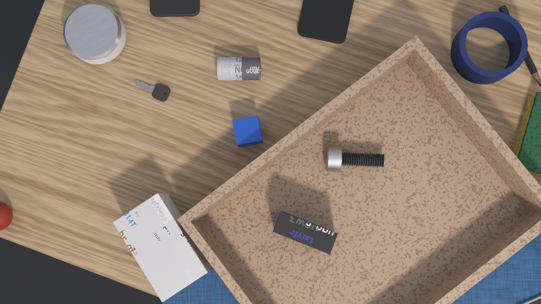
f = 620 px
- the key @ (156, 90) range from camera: 90.9 cm
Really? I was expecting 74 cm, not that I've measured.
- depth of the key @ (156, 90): 90.9 cm
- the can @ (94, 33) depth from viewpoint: 88.8 cm
